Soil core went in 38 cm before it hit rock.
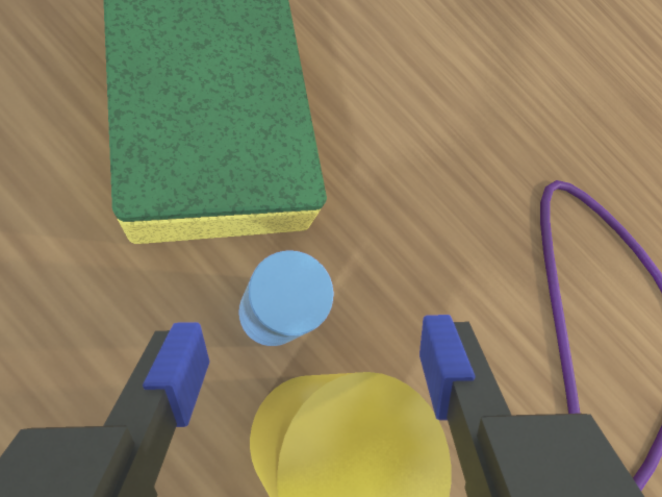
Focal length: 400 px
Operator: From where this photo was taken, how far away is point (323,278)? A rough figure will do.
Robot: ~13 cm
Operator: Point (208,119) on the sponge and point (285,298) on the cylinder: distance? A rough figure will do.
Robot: ~7 cm
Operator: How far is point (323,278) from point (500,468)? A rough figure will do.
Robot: ~8 cm
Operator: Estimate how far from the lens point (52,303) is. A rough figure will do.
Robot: ~14 cm
